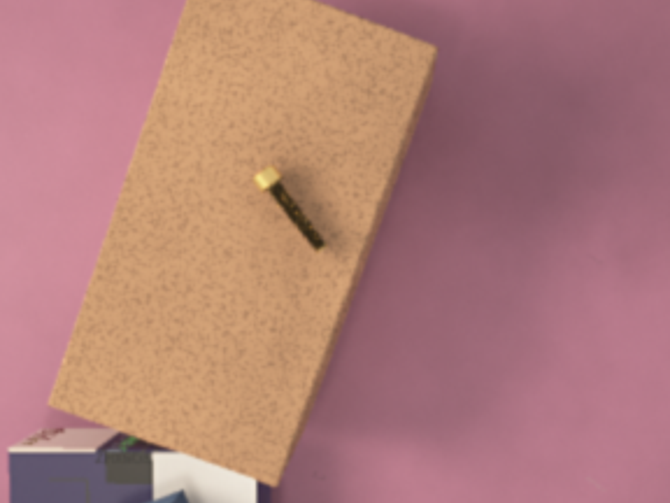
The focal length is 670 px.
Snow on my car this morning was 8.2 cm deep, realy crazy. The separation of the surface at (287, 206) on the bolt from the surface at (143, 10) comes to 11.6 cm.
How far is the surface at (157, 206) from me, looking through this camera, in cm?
The depth is 20.6 cm.
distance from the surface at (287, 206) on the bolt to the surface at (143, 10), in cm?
I get 11.6 cm.
